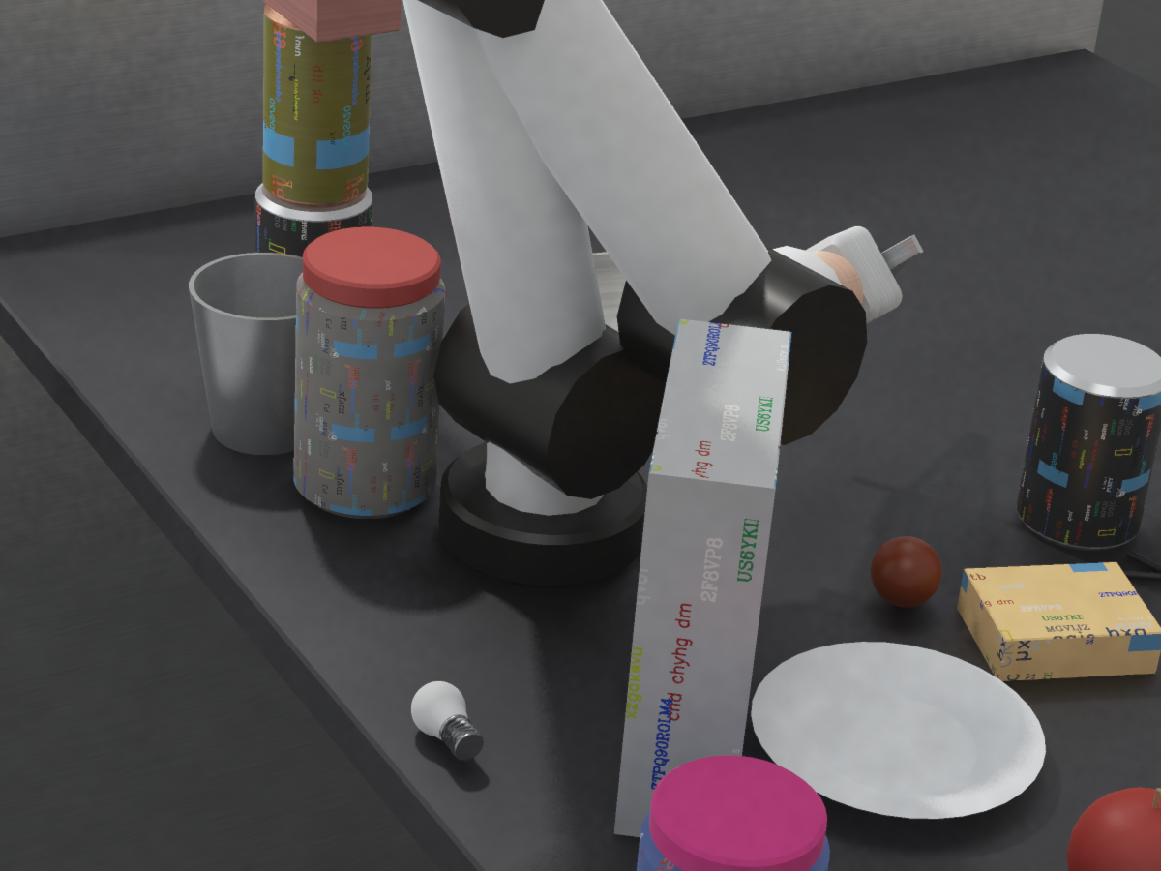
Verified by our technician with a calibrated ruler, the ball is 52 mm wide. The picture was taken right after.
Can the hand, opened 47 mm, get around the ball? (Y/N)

N.

